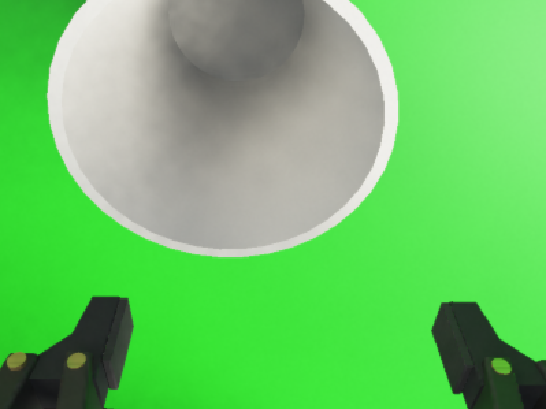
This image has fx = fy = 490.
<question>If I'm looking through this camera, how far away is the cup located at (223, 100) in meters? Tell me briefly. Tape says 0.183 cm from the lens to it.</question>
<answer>About 0.183 metres, going by the photo. Is 0.183 cm a typo?</answer>
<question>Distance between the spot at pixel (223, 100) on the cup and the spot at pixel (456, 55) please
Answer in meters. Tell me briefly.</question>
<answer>0.094 metres</answer>
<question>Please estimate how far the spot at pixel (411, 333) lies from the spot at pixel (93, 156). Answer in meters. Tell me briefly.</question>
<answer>I get 0.242 metres.</answer>
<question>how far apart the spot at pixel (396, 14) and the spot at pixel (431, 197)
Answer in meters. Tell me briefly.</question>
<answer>It's about 0.094 metres.</answer>
